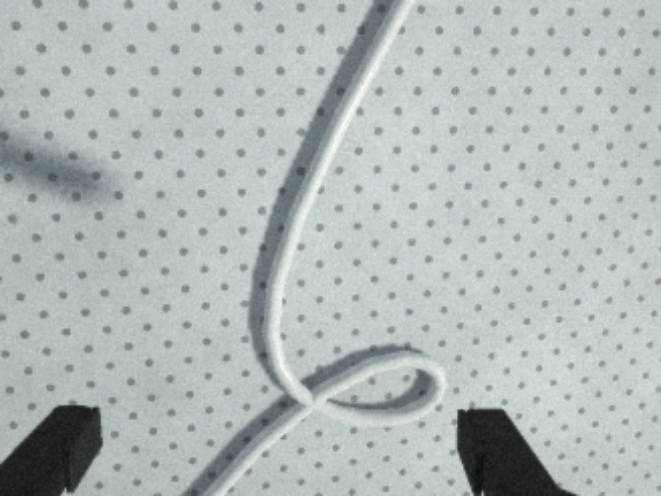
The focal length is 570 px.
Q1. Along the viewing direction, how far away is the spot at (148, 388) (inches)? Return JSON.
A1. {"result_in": 7.8}

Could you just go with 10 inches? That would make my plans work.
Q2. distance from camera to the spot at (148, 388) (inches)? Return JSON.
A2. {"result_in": 7.8}

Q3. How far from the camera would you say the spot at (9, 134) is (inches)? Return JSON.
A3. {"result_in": 6.5}

